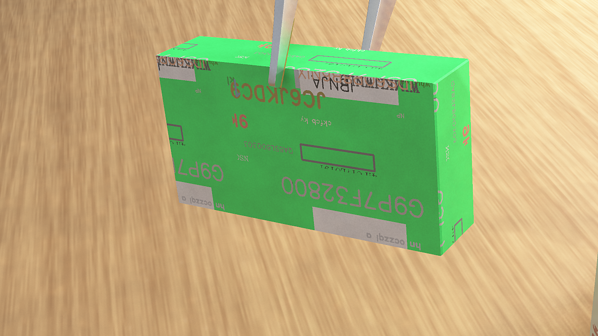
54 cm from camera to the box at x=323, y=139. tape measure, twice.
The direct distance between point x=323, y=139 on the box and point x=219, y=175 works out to 8.5 cm.
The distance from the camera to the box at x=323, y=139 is 54 cm.
